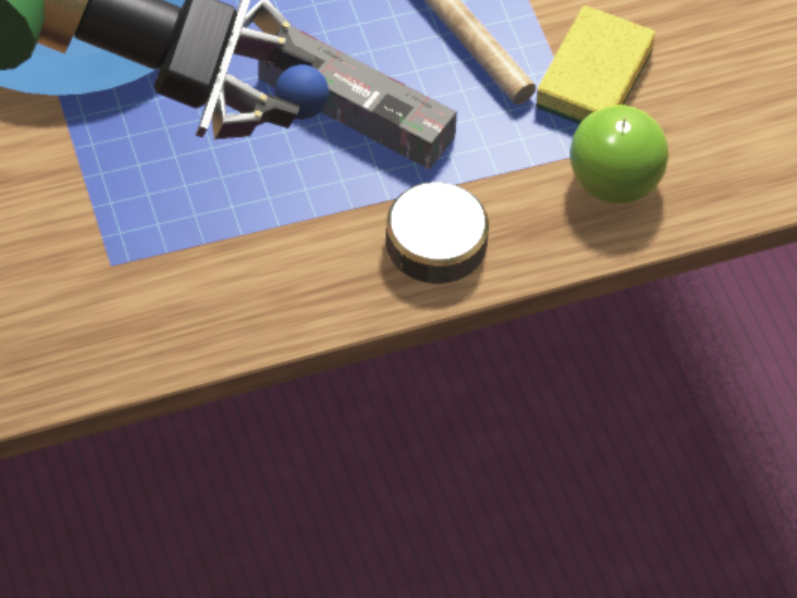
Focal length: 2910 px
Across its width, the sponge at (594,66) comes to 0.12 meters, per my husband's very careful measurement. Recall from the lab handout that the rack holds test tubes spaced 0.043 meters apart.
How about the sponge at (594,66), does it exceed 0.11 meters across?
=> Yes.
